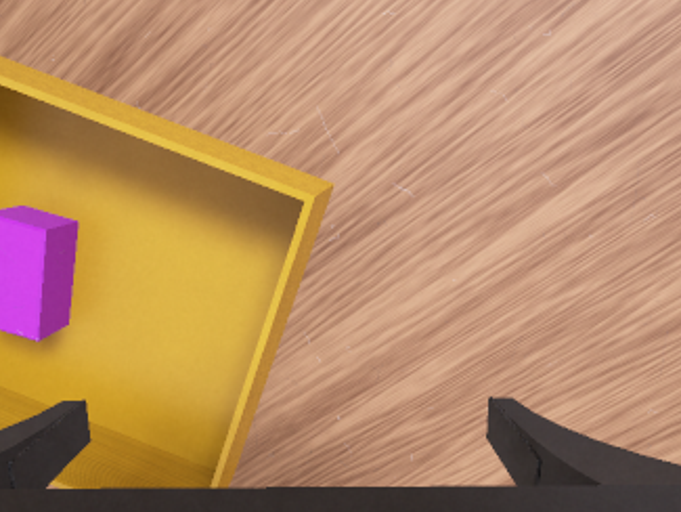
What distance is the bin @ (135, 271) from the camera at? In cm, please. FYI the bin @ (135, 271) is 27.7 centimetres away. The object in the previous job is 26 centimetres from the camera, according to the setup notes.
27.7 cm
